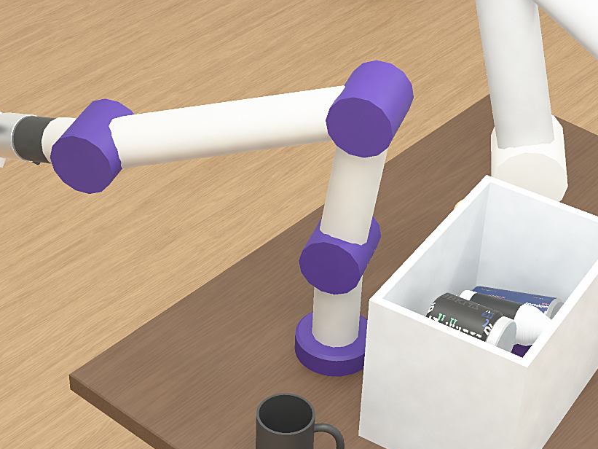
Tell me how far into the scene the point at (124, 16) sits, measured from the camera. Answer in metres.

4.08

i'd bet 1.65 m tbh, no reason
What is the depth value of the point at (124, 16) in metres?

4.08

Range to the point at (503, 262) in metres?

1.92

